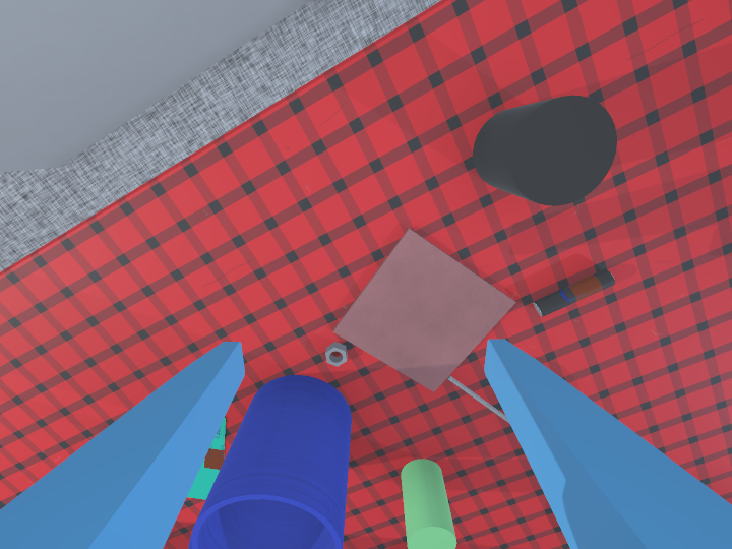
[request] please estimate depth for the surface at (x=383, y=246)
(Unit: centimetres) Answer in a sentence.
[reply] That's 21.3 cm.
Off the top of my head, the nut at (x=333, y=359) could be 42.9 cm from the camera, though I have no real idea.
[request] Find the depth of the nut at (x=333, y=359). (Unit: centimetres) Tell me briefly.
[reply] About 23.6 cm.
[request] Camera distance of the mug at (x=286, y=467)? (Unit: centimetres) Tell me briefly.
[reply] Somewhere near 17.7 cm.
